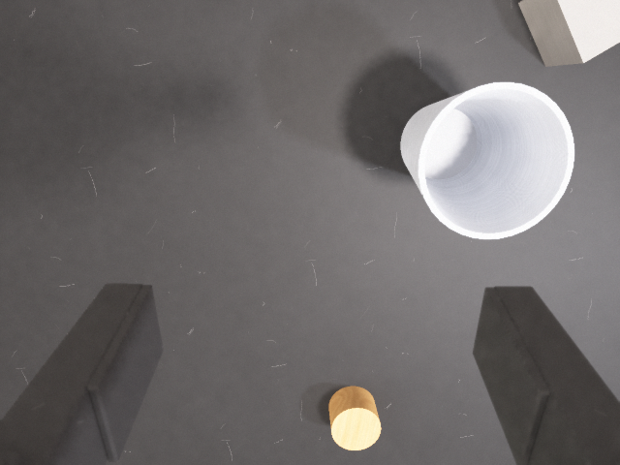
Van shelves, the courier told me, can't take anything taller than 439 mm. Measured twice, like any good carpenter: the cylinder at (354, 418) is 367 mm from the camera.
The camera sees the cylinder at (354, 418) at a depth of 367 mm.
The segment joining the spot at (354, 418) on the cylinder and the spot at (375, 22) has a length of 275 mm.
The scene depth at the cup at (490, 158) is 320 mm.
